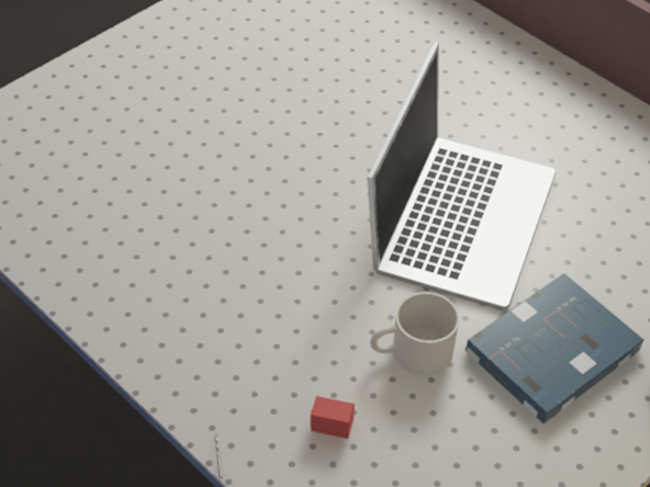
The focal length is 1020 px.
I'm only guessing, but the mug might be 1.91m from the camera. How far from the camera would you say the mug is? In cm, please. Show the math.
Physical size ≈ 9.8 cm
Edge pixels: (395, 315), (452, 350)
Size in pixels = √((452 − 395)² + (350 − 315)²) = 67 px
Depth = focal length × physical size / size in pixels = 1020 × 9.8 / 67 = 149.2 cm
